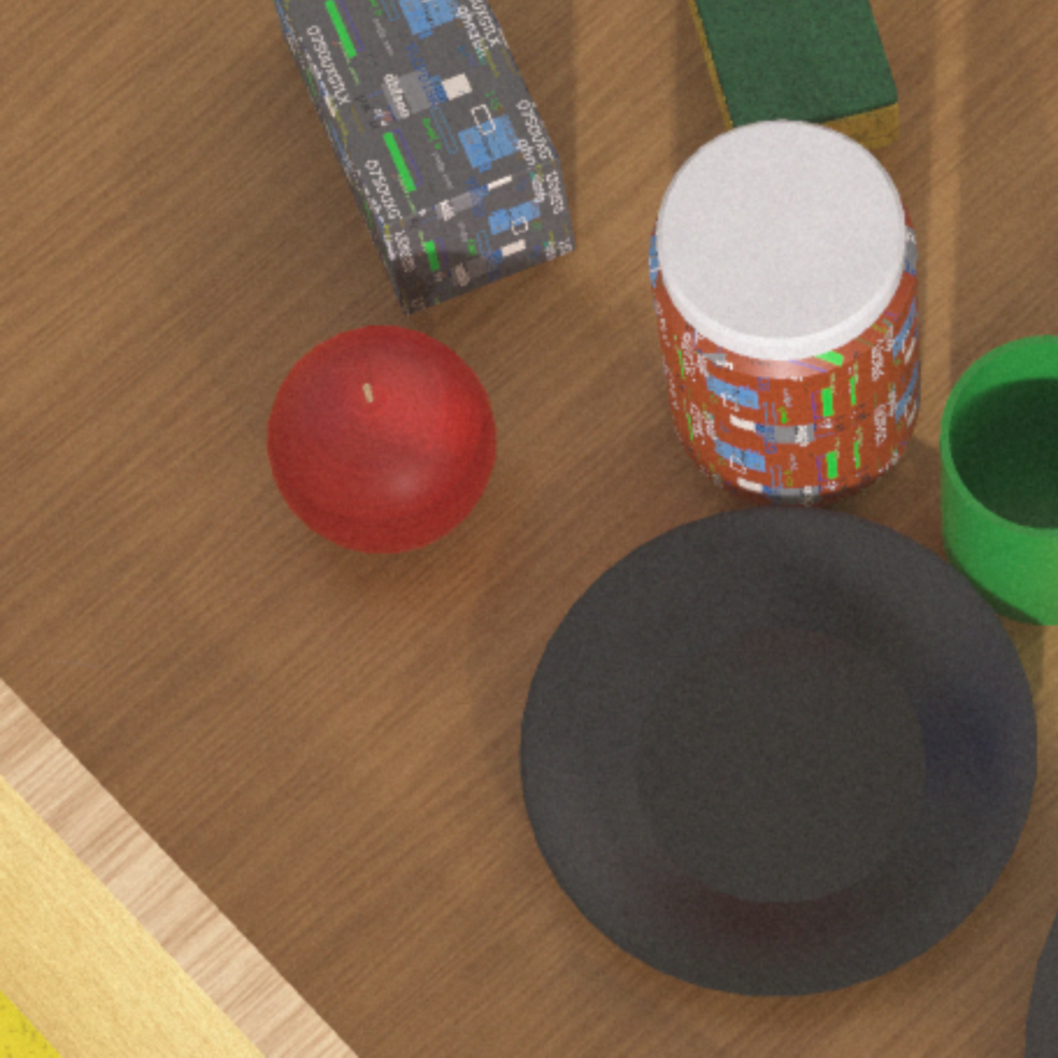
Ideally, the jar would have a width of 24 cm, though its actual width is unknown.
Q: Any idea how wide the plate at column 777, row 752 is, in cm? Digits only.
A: 17
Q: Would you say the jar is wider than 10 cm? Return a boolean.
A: False
